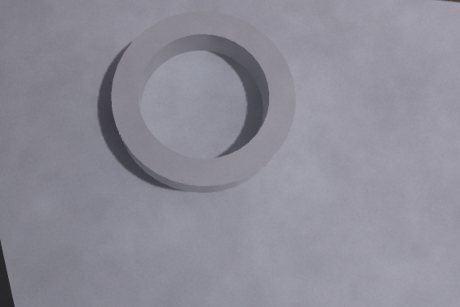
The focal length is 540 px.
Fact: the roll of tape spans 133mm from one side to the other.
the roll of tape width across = 133mm
